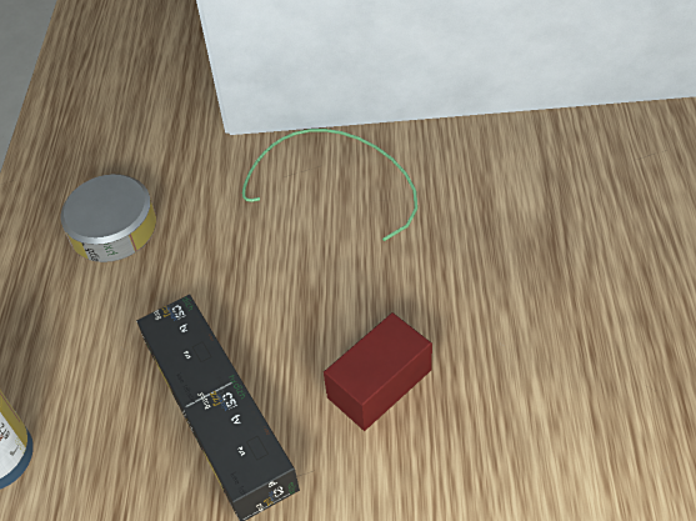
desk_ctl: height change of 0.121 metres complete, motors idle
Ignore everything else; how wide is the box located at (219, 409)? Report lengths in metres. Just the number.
0.049
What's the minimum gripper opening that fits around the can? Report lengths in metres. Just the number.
0.083
